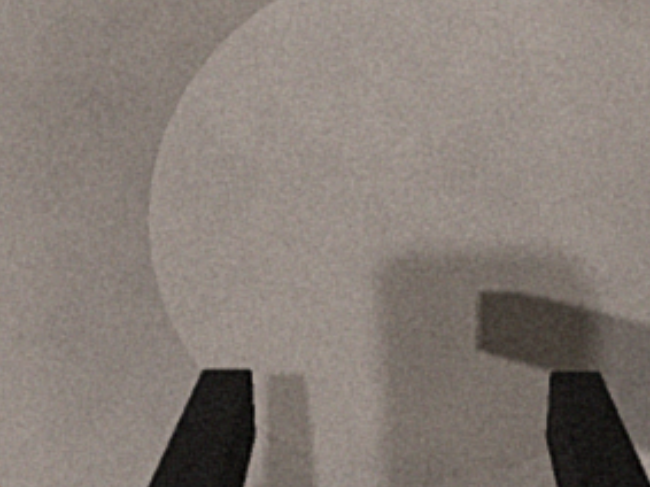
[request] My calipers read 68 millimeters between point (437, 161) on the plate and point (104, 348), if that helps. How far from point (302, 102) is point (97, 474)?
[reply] 78 millimeters.
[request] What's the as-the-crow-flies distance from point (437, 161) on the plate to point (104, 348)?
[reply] 68 millimeters.
